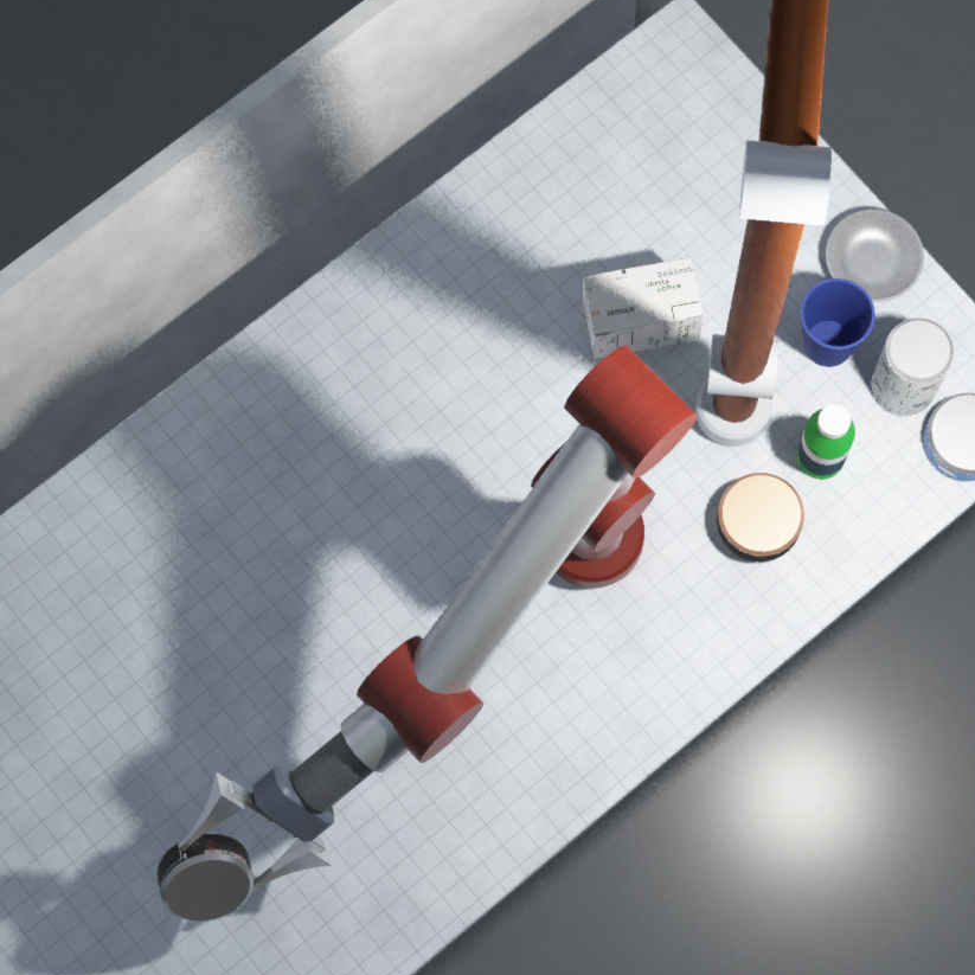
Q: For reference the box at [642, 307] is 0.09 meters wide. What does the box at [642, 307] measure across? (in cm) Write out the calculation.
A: Real size = 9.0 cm (given)
So the width is 9.0 cm.
